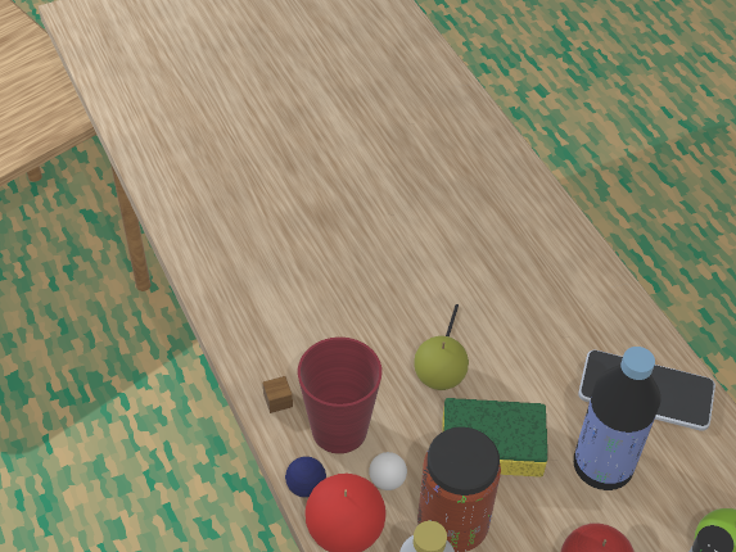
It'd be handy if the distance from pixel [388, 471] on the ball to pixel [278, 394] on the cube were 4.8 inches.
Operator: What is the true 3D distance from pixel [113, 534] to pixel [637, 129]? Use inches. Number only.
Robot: 54.8
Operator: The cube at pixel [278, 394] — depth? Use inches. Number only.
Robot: 51.5
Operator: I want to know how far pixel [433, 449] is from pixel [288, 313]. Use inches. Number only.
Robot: 13.1
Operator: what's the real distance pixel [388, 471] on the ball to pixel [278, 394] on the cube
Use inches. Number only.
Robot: 6.2
